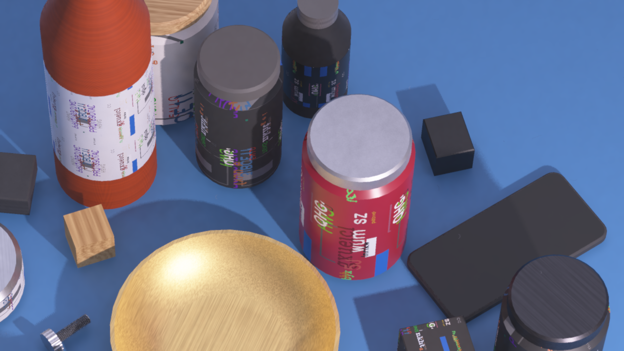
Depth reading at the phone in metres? 1.91 metres
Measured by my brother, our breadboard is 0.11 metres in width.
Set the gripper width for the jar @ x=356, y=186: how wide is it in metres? 0.08 metres
